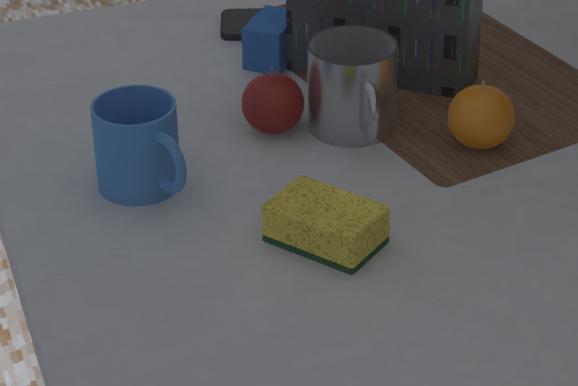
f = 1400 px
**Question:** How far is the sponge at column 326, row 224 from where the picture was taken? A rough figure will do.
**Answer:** Roughly 120cm.

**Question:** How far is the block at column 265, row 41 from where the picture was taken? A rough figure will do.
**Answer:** Roughly 150cm.

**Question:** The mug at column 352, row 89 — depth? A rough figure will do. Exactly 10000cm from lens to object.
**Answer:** It looks closer to 135cm, so I'd double-check that 10000cm.

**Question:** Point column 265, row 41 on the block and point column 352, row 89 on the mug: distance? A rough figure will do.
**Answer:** Roughly 18cm.

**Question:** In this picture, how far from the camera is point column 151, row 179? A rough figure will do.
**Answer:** Roughly 129cm.

